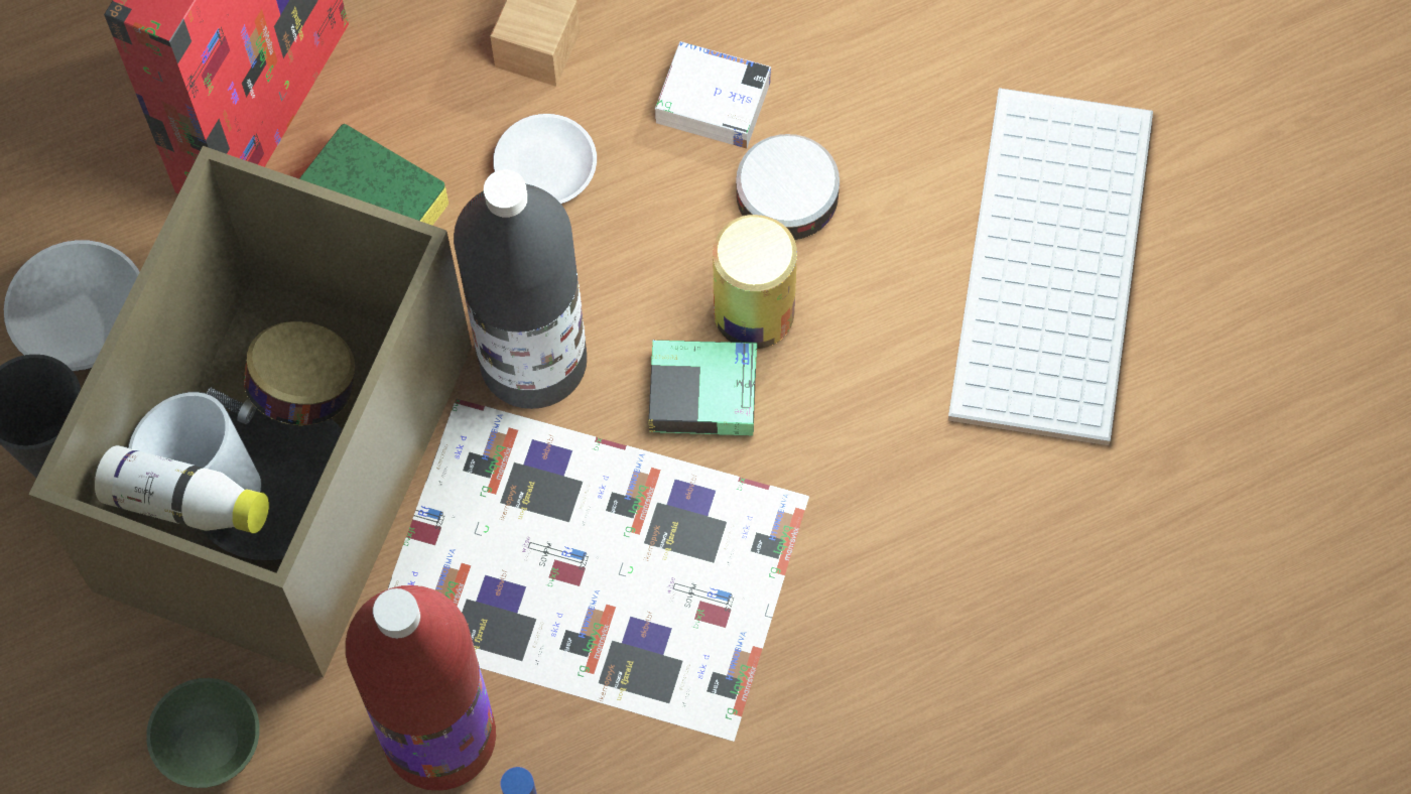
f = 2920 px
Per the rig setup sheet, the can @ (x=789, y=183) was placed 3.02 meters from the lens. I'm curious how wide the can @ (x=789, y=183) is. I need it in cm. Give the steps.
Distance from the camera ≈ 302.0 cm (given)
Edge pixels: (740, 161), (836, 205)
Size in the image = √((836 − 740)² + (205 − 161)²) = 106 px
Real size = distance from the camera × size in the image ÷ focal length = 302.0 × 106 ÷ 2920 = 11.0 cm
